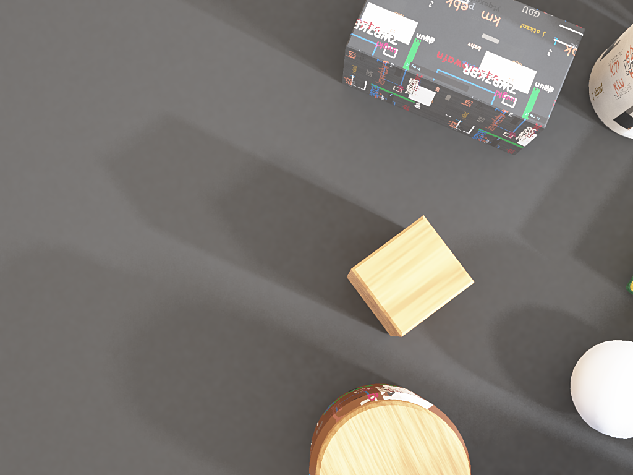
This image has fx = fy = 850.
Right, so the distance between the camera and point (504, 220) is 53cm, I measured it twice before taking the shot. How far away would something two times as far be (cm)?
106cm.
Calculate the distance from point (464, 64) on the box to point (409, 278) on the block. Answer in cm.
12.1cm.
